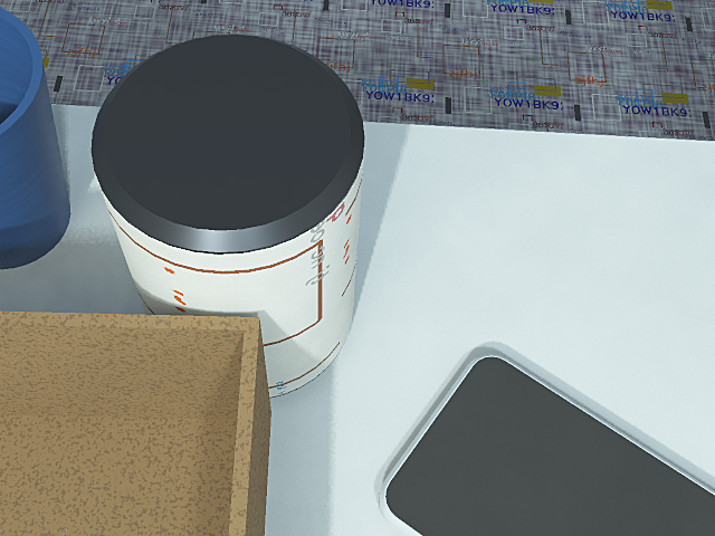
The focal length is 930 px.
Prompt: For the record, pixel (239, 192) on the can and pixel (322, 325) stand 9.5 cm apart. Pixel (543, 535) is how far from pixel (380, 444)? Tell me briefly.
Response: I get 8.3 cm.

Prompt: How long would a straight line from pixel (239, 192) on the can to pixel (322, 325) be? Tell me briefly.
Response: It's 9.5 cm.

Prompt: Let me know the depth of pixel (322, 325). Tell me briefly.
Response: 39.7 cm from the camera.

